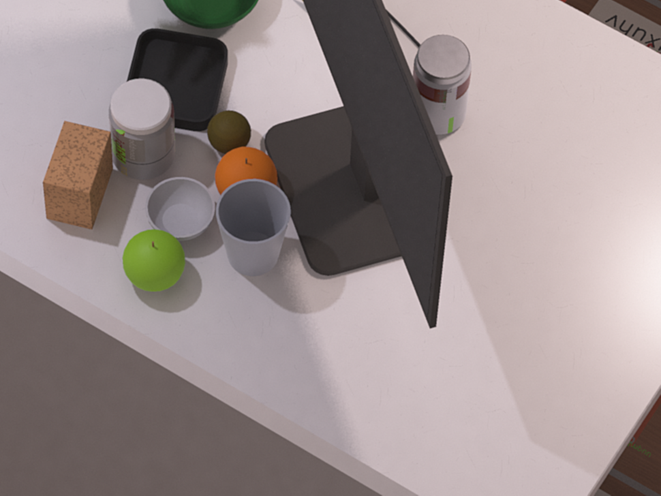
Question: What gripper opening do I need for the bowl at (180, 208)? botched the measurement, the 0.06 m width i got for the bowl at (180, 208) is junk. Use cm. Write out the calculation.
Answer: Distance ≈ 409.1 cm
Opposite edges: (150, 192), (210, 221)
Size in pixels = √((210 - 150)² + (221 - 192)²) = 67 px
Focal length ≈ 3370 px
Actual size = distance · size in pixels / focal length = 409.1 · 67 / 3370 = 8.1 cm
